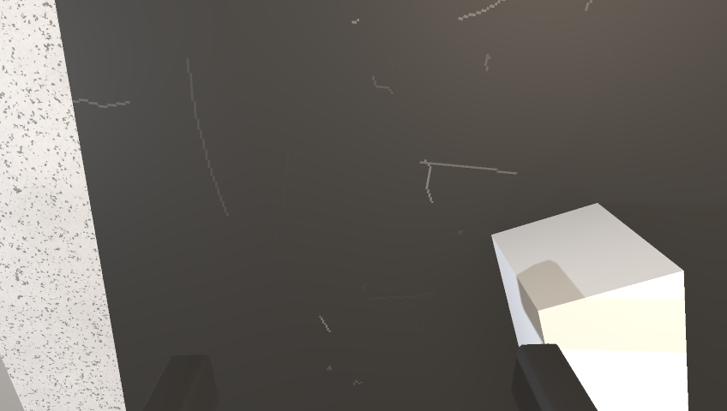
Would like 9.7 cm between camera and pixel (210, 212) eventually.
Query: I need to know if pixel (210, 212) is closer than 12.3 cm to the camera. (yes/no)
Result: no
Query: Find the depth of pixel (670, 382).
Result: about 12.4 cm
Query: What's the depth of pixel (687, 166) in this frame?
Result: about 14.1 cm
